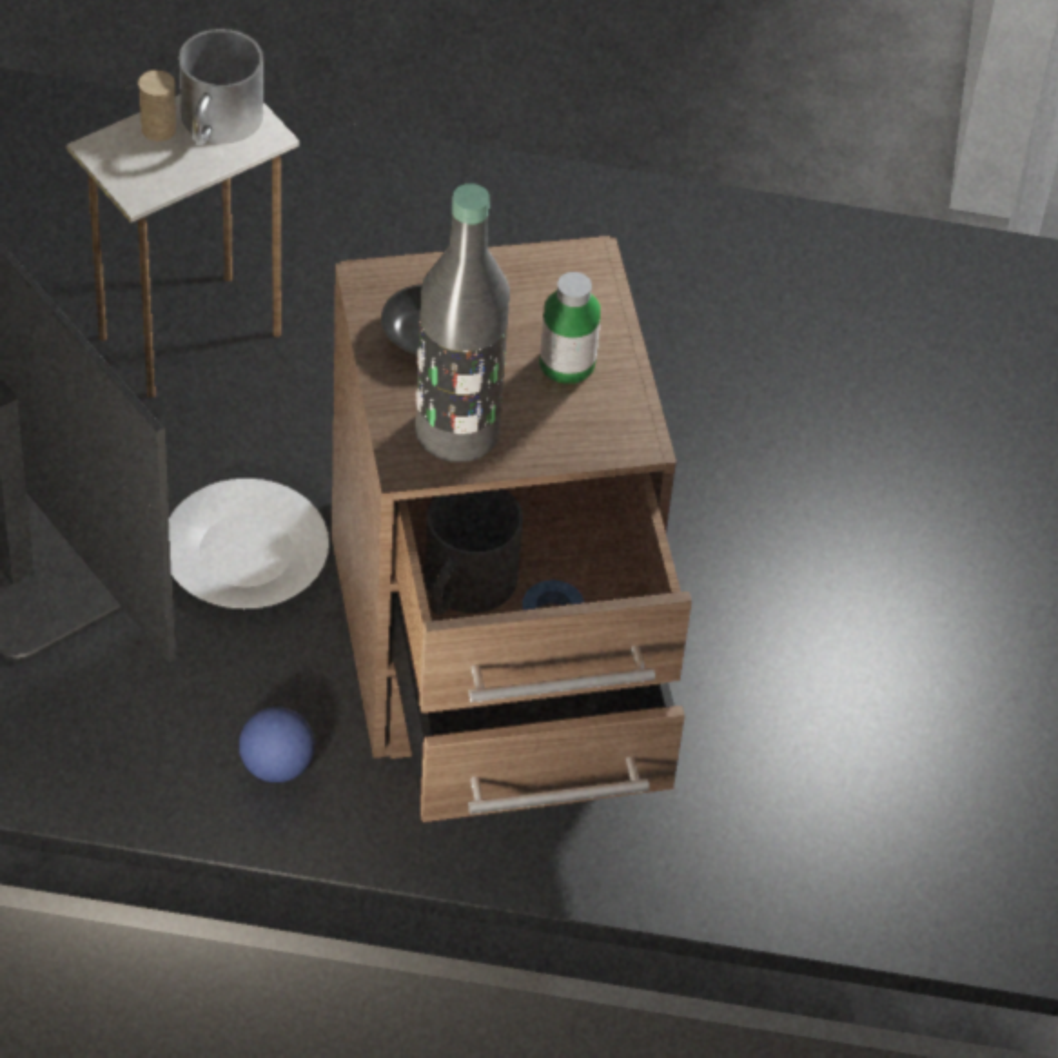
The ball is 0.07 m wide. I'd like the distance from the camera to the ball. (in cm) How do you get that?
Real size = 7.0 cm (as stated)
Edge pixels: (240, 744), (314, 744)
Size in pixels = 314 - 240 = 74 px
Focal length: about 3360 px
Depth = focal length * real size / size in pixels = 3360 * 7.0 / 74 = 317.8 cm
